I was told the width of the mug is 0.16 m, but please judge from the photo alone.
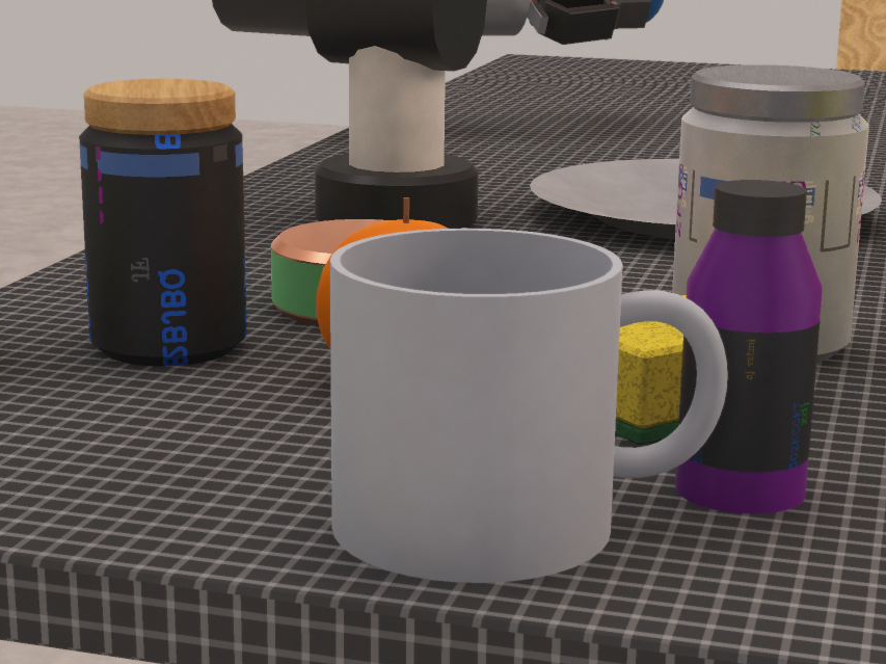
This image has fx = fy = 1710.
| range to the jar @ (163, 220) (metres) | 0.7 |
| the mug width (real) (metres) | 0.13 |
